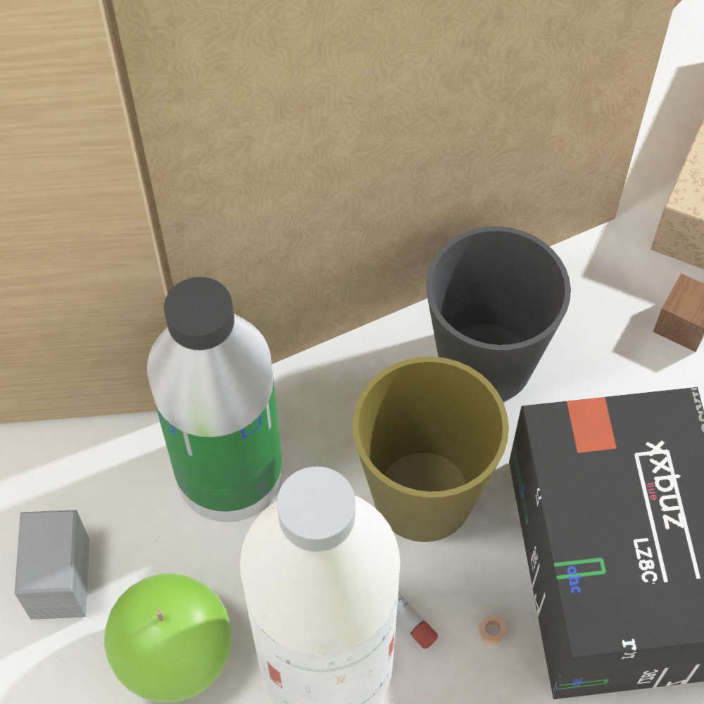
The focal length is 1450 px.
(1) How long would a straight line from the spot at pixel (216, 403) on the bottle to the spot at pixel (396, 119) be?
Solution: 15.7 cm
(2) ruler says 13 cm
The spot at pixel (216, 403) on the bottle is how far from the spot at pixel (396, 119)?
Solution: 13 cm
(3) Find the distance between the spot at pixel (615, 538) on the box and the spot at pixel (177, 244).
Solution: 20.8 cm
